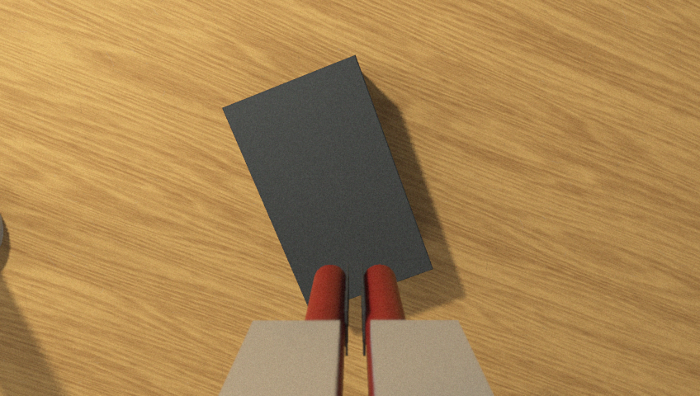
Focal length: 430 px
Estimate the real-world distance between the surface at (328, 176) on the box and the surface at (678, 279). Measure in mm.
328 mm

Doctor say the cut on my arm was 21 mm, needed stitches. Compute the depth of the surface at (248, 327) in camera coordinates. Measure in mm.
385 mm

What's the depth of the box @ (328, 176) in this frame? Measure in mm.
302 mm

